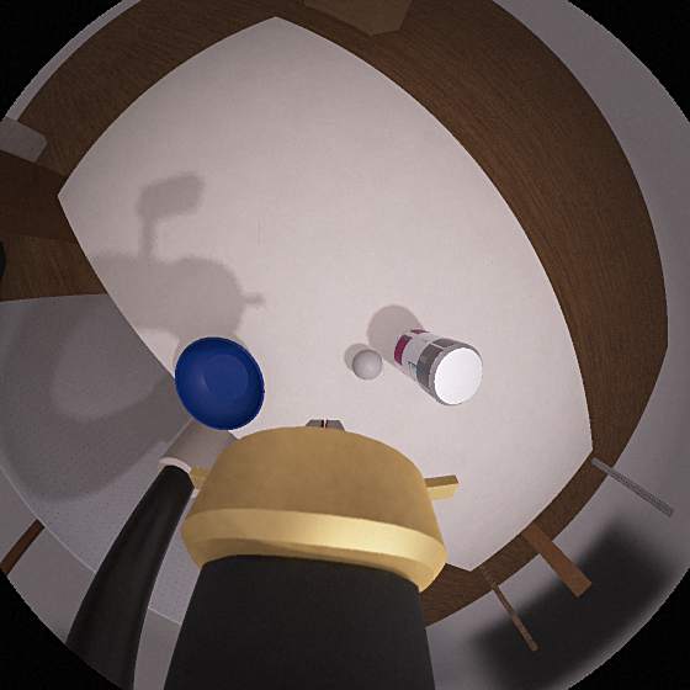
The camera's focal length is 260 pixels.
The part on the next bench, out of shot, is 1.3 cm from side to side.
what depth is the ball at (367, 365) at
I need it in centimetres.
About 30.5 cm from the camera.

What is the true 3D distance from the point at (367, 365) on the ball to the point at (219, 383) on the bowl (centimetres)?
They're about 20.1 cm apart.

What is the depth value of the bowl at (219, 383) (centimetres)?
Maybe 31.9 cm.

